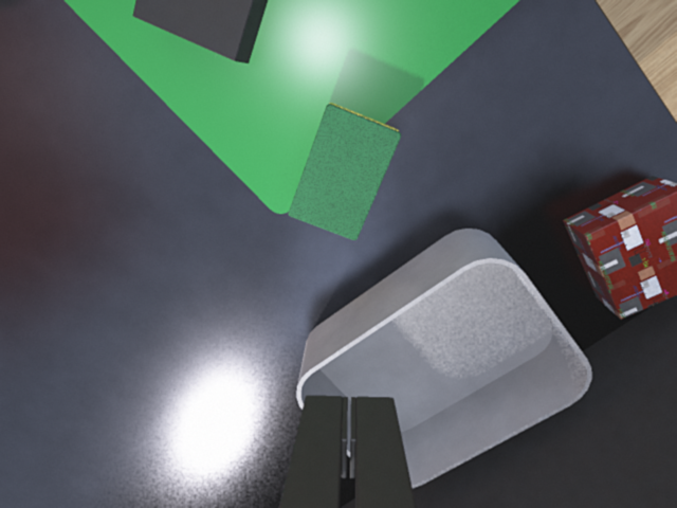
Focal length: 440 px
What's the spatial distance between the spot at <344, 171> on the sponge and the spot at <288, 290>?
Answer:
Around 14.4cm.
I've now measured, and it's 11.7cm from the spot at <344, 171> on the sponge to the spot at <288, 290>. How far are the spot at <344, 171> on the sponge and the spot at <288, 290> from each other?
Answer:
I get 11.7cm.
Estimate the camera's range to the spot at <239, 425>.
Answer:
42.6cm.
